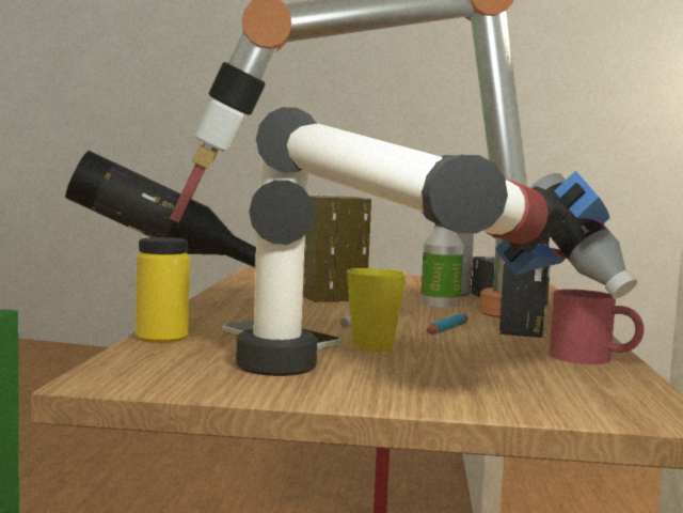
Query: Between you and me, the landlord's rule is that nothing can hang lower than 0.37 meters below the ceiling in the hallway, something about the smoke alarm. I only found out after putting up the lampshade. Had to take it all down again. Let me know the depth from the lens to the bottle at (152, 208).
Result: I'd estimate 1.135 meters.
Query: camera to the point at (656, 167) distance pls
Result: 4.006 meters, roughly.
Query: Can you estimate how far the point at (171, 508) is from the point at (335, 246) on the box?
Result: Around 1.703 meters.
